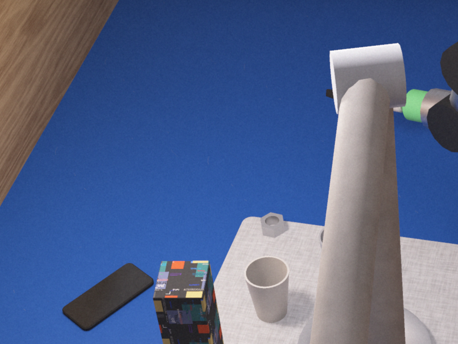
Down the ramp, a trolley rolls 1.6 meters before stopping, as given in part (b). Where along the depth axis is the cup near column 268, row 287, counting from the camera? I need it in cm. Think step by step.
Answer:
Actual size ~ 10.4 cm
Endpoints: (266, 256), (266, 322)
Size in pixels = 322 - 256 = 66 px
Focal length ~ 1140 px
Depth = focal length * actual size / size in pixels = 1140 * 10.4 / 66 = 179.6 cm
